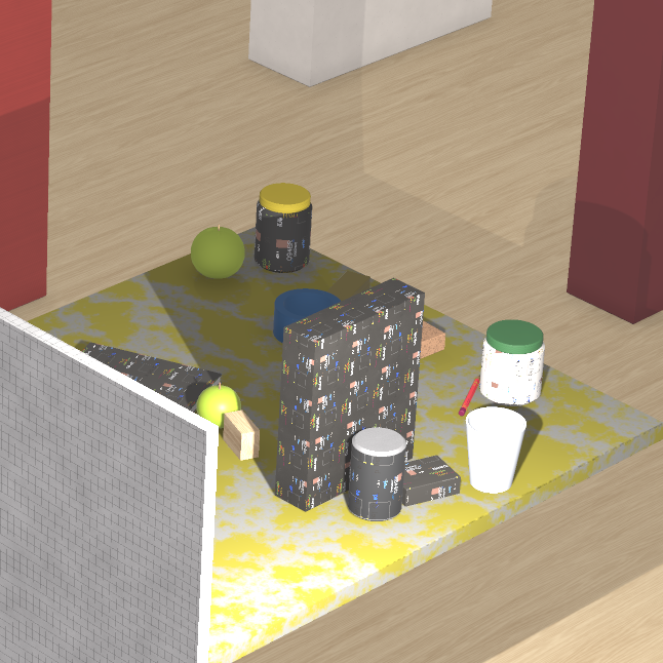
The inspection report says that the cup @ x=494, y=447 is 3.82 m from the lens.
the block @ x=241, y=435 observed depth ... 3.87 m
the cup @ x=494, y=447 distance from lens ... 3.82 m
